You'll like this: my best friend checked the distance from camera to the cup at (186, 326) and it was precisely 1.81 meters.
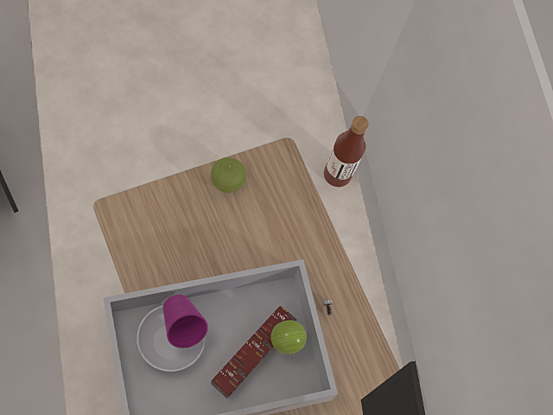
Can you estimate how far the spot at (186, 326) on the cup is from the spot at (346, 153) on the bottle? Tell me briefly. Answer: 0.52 meters
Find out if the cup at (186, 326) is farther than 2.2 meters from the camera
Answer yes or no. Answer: no
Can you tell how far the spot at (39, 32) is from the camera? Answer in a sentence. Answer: It's 2.1 meters away.
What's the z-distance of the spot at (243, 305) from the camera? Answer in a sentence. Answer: That's 1.9 meters.
